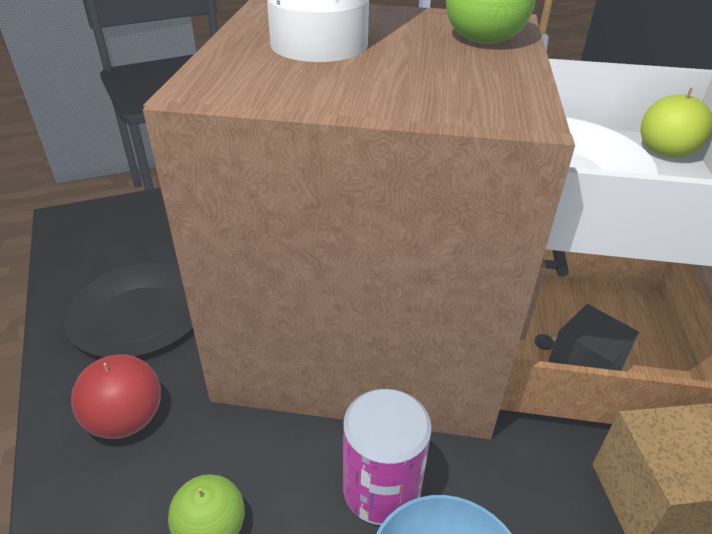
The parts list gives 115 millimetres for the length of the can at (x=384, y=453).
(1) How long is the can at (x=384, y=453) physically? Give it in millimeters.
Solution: 115 millimetres.
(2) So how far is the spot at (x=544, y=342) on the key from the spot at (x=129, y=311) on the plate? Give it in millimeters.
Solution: 507 millimetres.
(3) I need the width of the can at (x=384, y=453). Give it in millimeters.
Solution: 69 millimetres.
